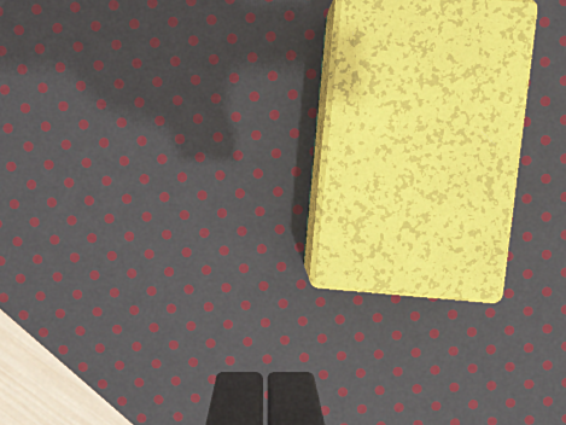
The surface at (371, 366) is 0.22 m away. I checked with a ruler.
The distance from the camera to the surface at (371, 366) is 0.22 m.
